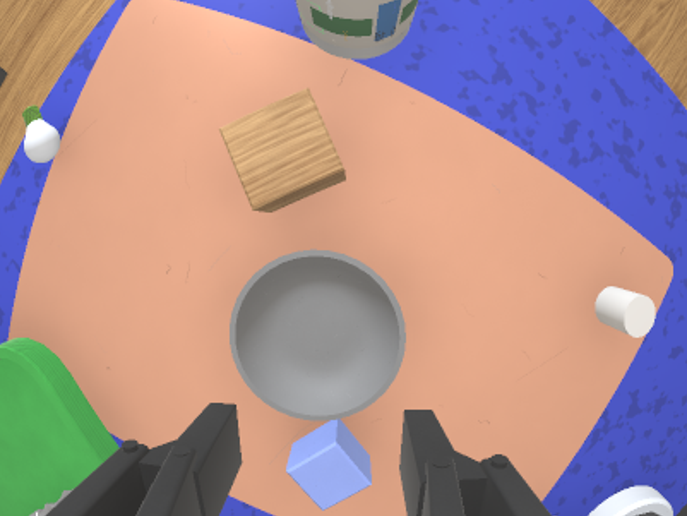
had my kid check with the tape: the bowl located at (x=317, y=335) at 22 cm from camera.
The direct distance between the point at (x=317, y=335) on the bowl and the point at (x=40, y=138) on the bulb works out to 20 cm.
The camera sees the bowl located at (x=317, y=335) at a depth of 22 cm.
